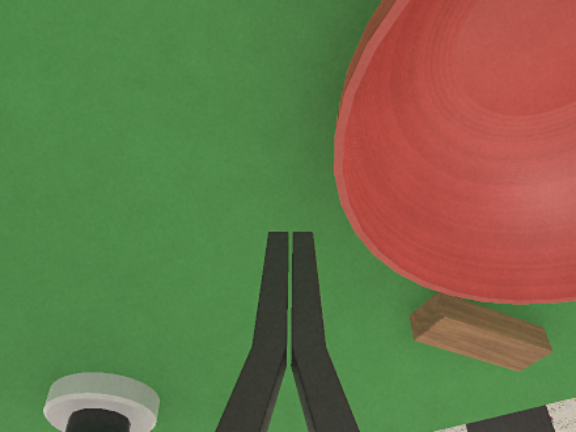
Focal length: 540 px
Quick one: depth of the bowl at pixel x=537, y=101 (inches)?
~9.4 inches

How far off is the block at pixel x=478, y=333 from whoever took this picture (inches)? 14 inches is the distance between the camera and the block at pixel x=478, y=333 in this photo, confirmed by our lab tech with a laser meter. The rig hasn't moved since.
14 inches

